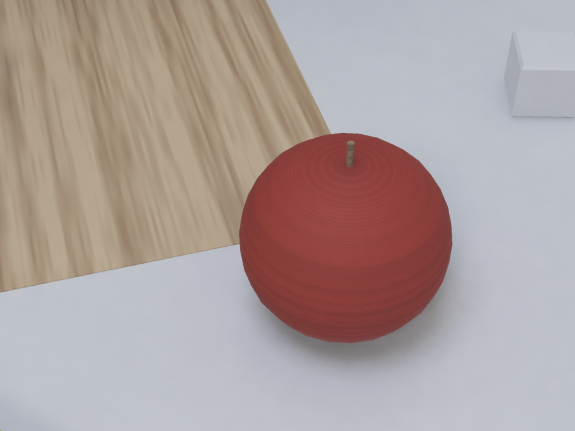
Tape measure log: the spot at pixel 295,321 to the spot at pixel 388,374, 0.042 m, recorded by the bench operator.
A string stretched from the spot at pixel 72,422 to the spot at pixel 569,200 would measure 0.218 m.
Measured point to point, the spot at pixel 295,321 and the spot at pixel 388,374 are 0.042 m apart.
